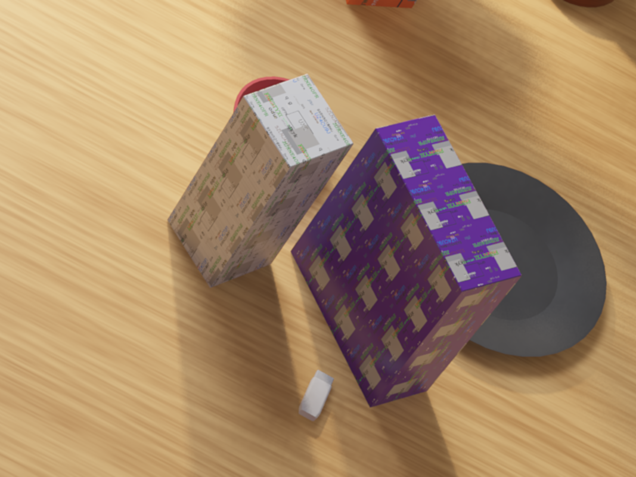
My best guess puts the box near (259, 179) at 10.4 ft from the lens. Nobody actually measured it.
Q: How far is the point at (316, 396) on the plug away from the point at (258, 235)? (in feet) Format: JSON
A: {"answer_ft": 0.5}
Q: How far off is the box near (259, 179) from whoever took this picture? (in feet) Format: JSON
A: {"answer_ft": 8.5}
